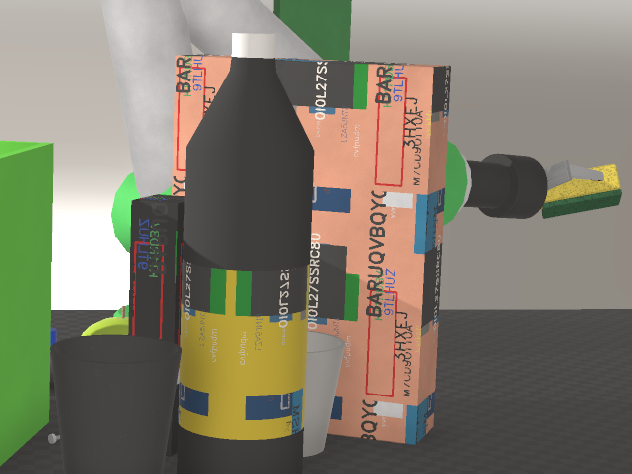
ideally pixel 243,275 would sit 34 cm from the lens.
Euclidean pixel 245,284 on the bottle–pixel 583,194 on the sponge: 83 cm.
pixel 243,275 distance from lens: 103 cm.
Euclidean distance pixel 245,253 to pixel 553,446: 33 cm.
